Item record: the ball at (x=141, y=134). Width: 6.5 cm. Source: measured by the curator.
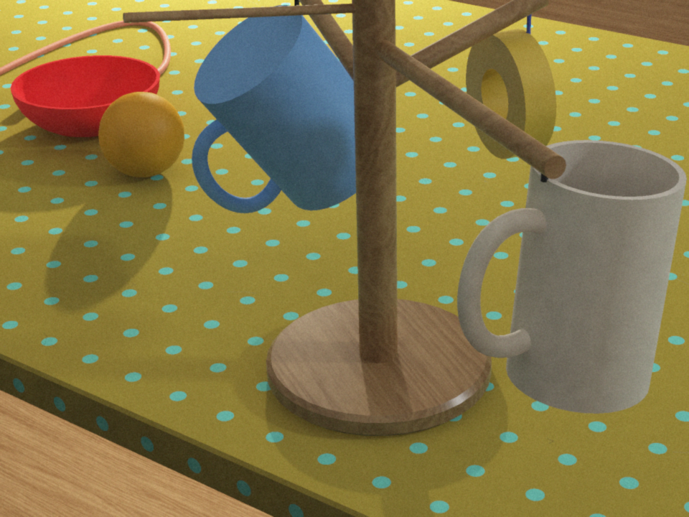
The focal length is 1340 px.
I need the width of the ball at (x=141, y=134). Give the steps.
Real span ≈ 6.5 cm, as given
No estimate is needed, so the answer is 6.5 cm.
